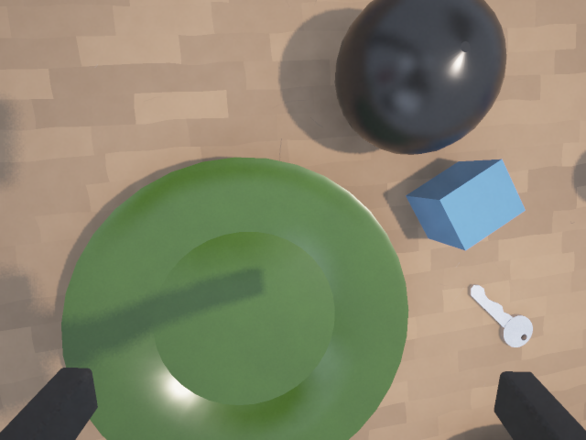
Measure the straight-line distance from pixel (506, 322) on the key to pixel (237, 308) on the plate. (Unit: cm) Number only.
15.7

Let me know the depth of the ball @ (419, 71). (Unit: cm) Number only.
12.2

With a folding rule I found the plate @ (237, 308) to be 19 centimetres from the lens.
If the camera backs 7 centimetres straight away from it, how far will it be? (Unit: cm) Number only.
26

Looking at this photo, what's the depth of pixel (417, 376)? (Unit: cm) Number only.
21.9

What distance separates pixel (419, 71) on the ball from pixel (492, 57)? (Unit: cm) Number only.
2.8

